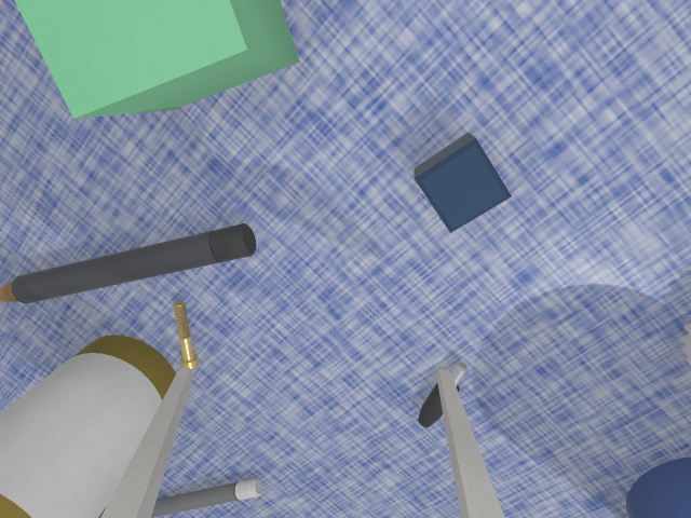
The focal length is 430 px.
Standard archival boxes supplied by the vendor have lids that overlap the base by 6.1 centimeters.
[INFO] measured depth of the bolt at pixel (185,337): 19 centimeters
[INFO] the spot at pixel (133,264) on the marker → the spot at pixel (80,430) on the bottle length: 6 centimeters
